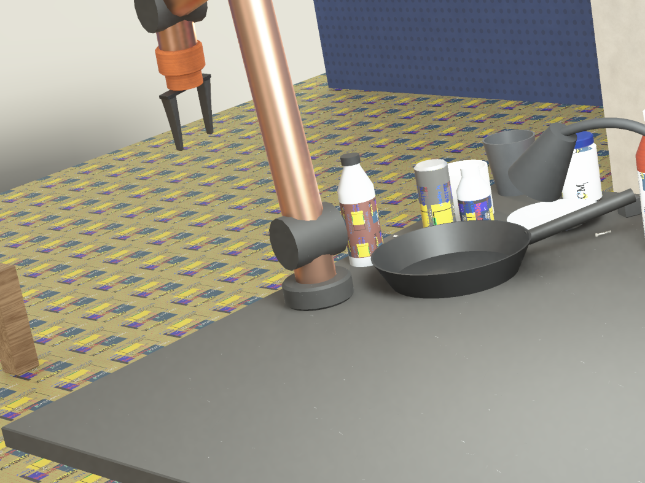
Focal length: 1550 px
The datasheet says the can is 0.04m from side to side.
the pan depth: 1.85m
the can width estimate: 0.04m
